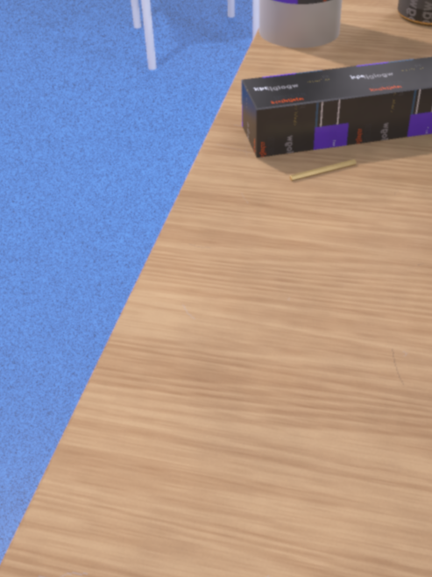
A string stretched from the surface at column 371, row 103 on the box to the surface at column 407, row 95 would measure 27 millimeters.
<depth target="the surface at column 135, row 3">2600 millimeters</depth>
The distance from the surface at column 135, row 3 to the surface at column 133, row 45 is 189 millimeters.
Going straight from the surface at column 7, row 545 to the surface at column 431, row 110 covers 994 millimeters.
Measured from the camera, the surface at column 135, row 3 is 2600 millimeters away.
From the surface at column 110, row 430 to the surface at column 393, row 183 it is 251 millimeters.
